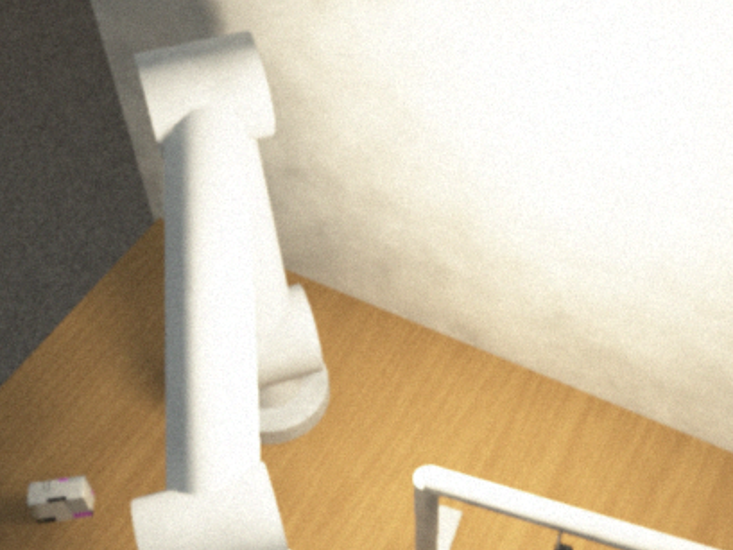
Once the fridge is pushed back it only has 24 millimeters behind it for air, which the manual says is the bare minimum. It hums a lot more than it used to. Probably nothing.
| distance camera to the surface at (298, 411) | 1217 millimeters |
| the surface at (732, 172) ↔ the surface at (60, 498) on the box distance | 771 millimeters |
